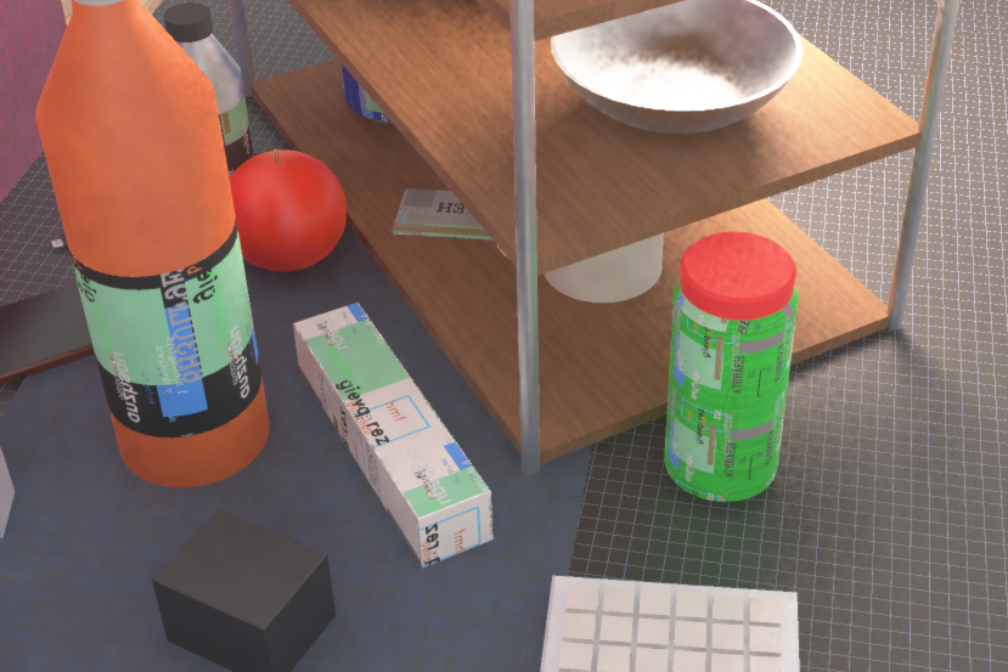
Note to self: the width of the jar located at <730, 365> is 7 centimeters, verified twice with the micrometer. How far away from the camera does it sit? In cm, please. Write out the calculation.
Actual size ≈ 7.0 cm (given)
Endpoints: (670, 363), (788, 370)
Apparent size = √((788 - 670)² + (370 - 363)²) = 118 px
Focal length ≈ 1540 px
Distance from the camera = focal length · actual size / apparent size = 1540 · 7.0 / 118 = 91.4 cm
